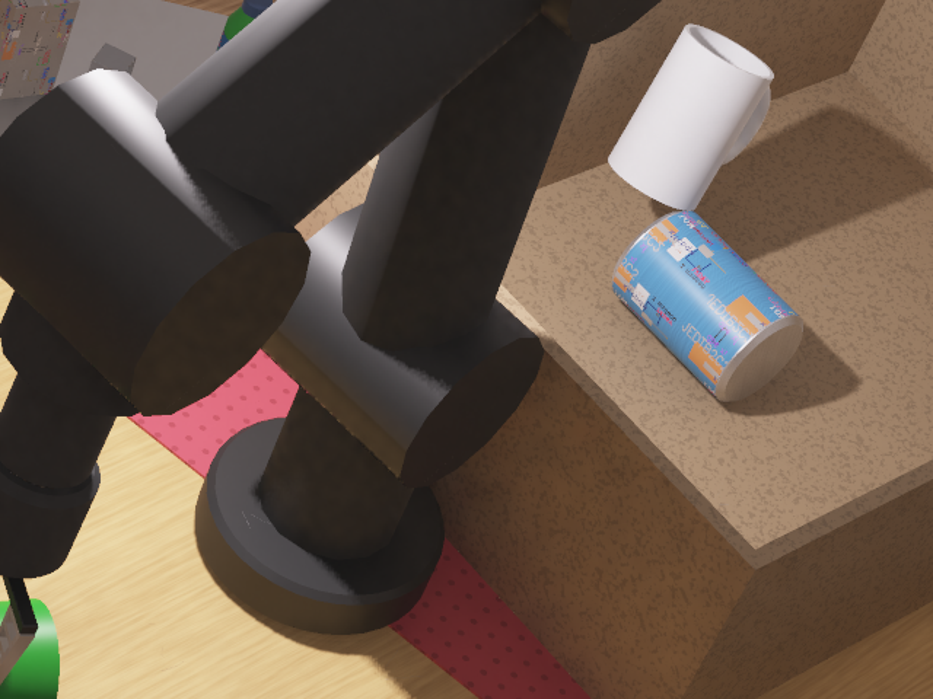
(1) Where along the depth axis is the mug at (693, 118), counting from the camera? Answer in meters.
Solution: 2.11 metres
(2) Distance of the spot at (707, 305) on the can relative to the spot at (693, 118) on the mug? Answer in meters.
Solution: 0.12 metres
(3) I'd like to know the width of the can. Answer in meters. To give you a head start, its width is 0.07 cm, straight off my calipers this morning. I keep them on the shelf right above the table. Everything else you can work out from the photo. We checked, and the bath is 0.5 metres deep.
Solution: About 0.07 metres, going by the photo. Is 0.07 cm a typo?
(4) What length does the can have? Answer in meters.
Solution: 0.12 metres
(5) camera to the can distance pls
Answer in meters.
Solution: 2.1 metres
